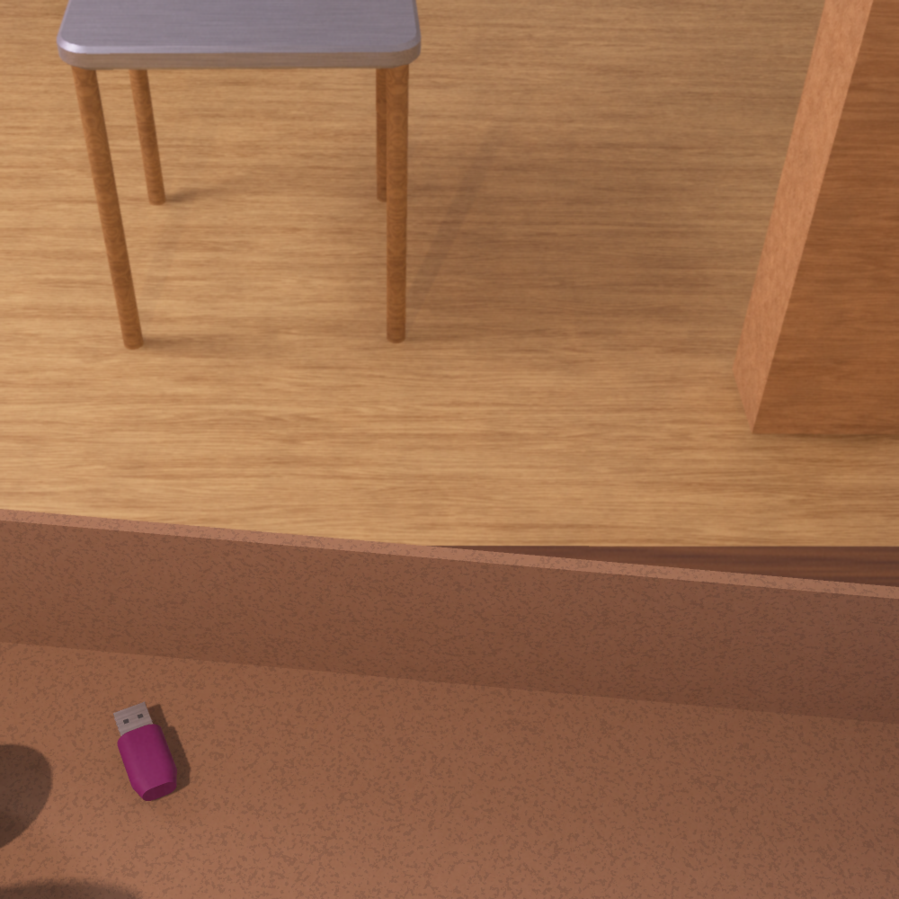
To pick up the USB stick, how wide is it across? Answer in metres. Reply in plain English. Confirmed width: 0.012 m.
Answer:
The width of the USB stick is 0.012 m.
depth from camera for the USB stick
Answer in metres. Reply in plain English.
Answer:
The camera is separated from the USB stick by 0.328 m.
